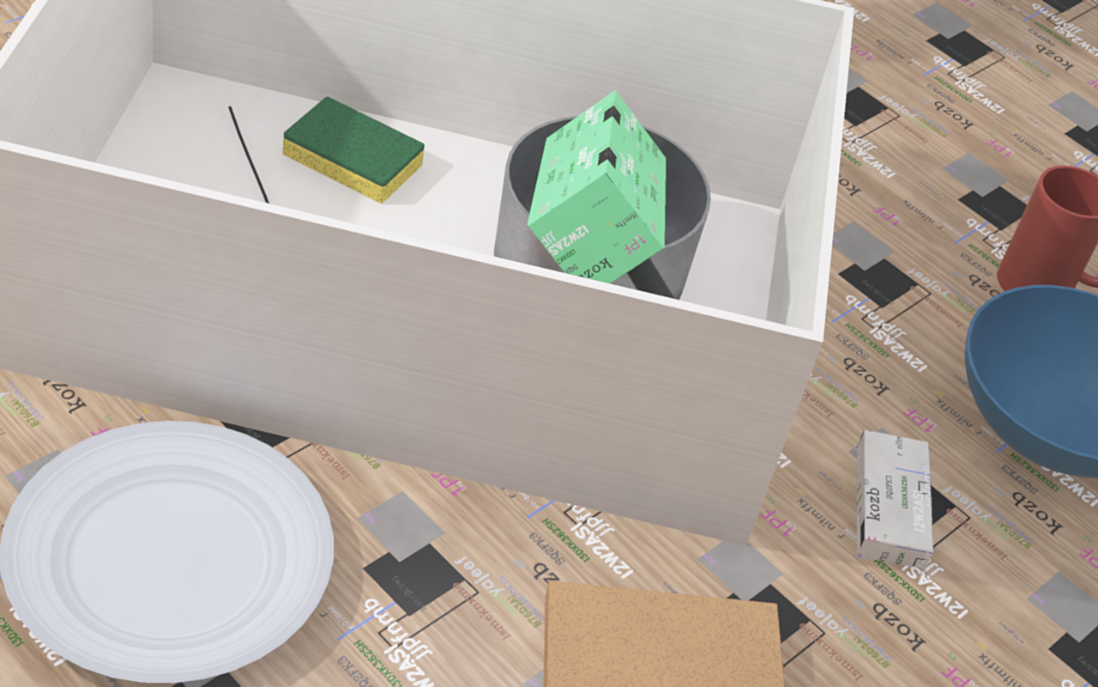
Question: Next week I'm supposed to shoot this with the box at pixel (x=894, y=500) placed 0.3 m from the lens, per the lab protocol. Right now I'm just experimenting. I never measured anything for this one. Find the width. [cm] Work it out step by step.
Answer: Depth ≈ 133.9 cm
Edge pixels: (857, 499), (930, 499)
Apparent size = 930 − 857 = 73 px
Focal length ≈ 1760 px
True size = depth × apparent size ÷ focal length = 133.9 × 73 ÷ 1760 = 5.6 cm
